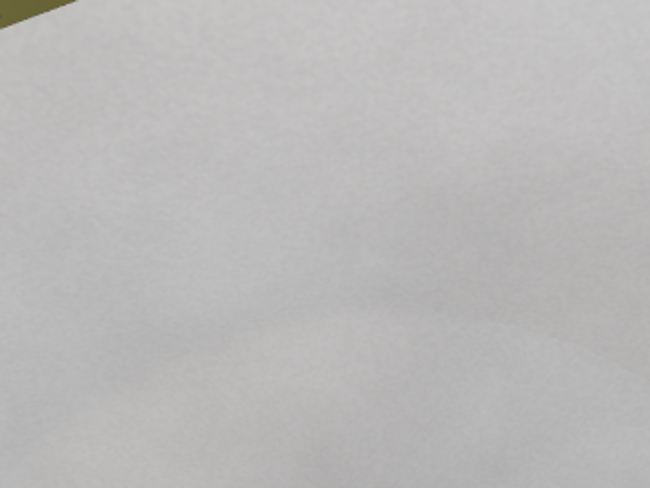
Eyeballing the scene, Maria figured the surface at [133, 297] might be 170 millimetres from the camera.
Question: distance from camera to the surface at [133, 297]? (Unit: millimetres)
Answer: Around 97 millimetres.

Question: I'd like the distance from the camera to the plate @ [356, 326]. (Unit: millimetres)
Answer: Around 105 millimetres.

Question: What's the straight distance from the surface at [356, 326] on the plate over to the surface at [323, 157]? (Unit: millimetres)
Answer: Around 31 millimetres.

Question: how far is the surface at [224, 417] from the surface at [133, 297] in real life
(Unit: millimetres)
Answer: Around 25 millimetres.

